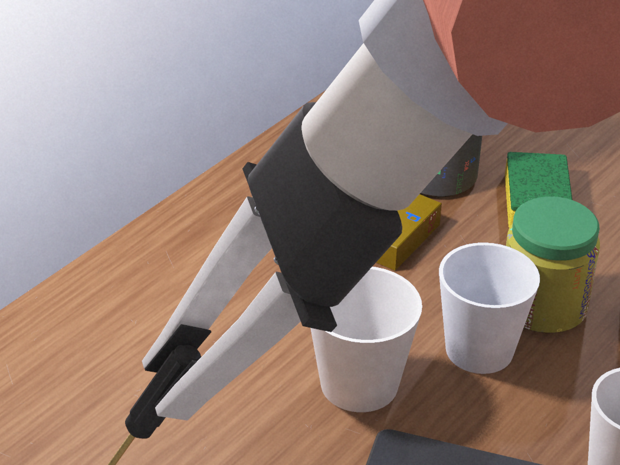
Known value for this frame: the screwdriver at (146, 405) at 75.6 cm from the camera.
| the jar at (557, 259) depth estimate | 114.9 cm |
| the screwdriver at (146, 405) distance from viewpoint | 75.6 cm |
